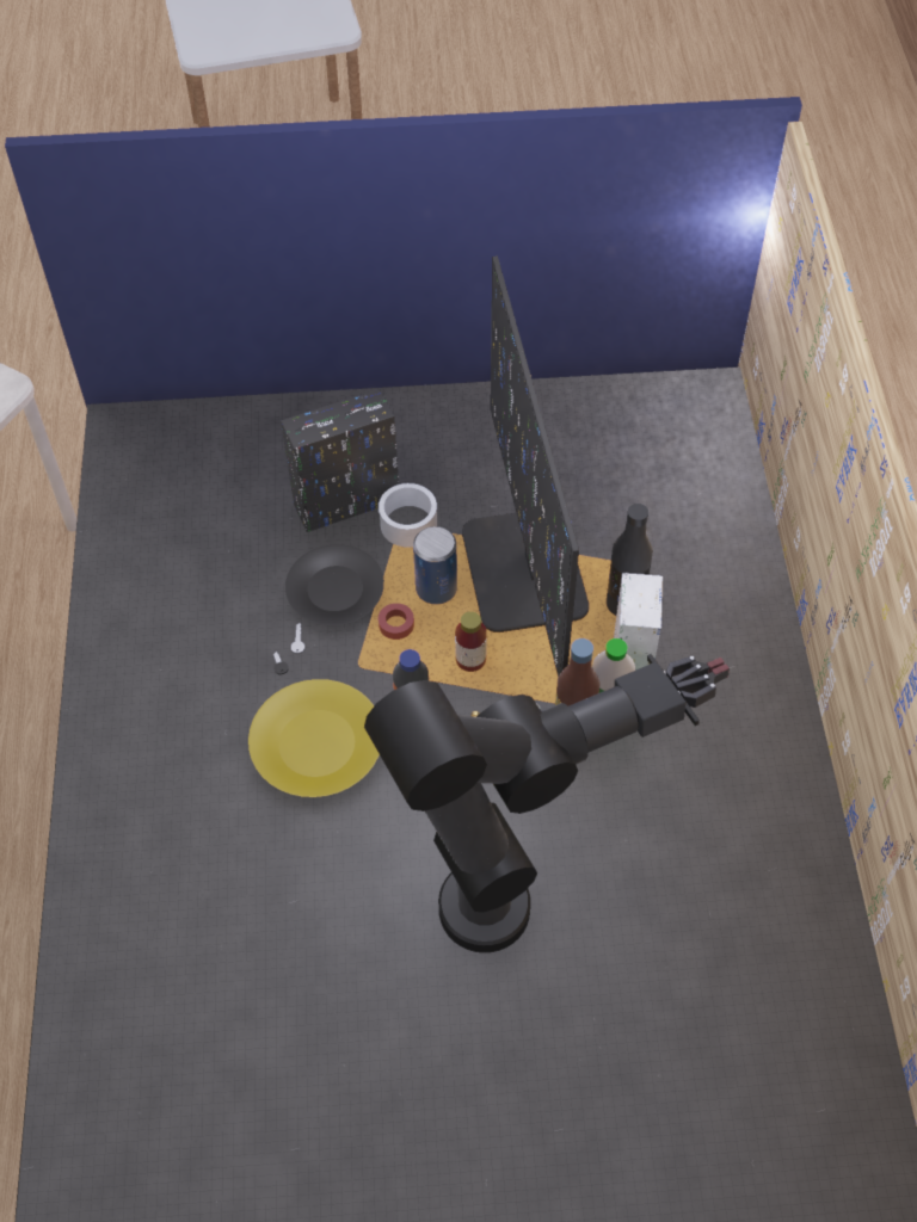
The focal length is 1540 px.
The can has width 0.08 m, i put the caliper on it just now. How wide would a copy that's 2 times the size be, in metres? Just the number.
0.16

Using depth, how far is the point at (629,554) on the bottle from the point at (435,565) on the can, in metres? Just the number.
0.37

